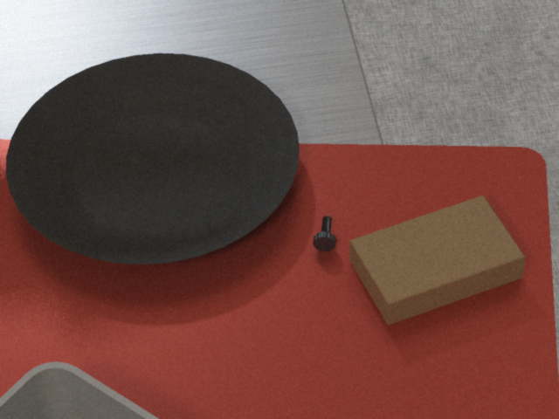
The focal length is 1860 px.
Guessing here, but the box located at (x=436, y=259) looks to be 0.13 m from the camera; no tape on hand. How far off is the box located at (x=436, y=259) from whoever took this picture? 1.132 m.
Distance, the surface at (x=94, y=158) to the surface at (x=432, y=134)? 1.204 m.
